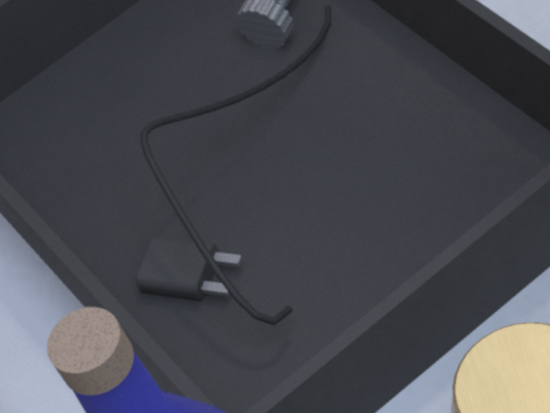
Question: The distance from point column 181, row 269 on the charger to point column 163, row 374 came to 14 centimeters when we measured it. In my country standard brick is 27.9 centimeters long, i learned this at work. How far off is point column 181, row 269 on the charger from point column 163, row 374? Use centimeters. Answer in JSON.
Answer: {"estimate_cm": 14}

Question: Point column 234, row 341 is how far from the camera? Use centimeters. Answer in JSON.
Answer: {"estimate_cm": 115.4}

